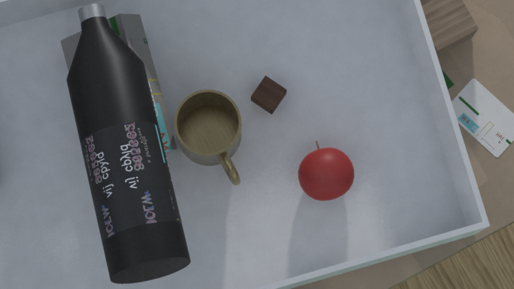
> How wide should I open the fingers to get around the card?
0.05 meters
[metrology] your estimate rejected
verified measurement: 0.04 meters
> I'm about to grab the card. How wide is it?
0.04 meters
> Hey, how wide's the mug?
0.06 meters
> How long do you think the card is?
0.06 meters
